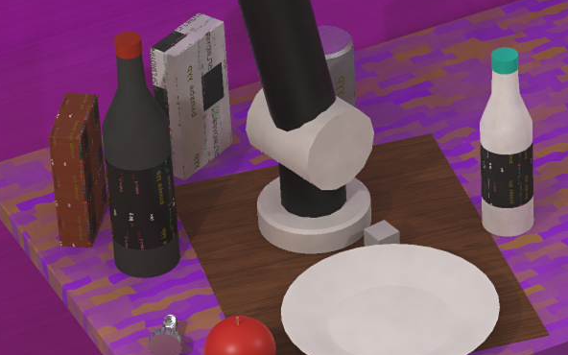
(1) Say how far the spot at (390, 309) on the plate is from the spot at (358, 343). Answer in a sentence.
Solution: Measured point to point, the spot at (390, 309) on the plate and the spot at (358, 343) are 0.07 meters apart.
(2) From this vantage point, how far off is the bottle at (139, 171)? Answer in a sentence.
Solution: The bottle at (139, 171) has a depth from the camera of 3.93 meters.
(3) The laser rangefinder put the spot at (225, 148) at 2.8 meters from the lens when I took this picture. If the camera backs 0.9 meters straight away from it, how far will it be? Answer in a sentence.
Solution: That would be 3.7 meters.
